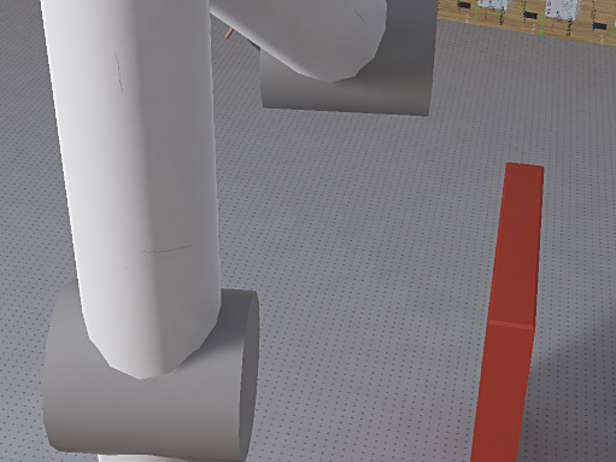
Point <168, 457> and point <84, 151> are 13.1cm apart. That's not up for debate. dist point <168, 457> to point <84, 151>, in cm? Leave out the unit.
13.1
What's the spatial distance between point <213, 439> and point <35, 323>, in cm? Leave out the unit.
144.8
